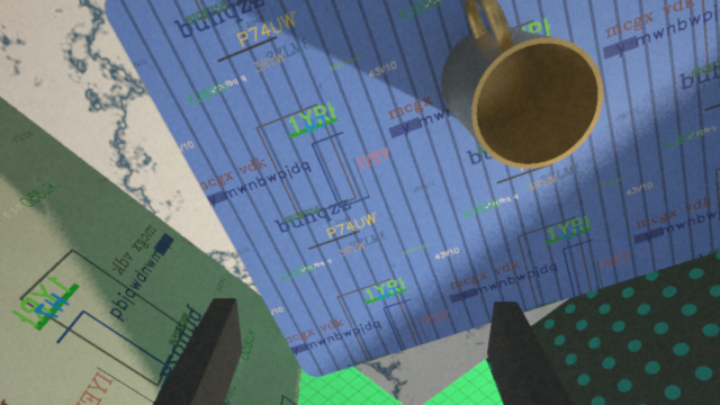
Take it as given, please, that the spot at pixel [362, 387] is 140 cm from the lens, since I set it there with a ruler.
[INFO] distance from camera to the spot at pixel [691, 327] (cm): 66.6
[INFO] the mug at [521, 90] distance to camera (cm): 39.4
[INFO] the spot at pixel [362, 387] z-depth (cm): 140
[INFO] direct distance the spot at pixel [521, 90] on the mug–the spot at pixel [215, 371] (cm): 35.4
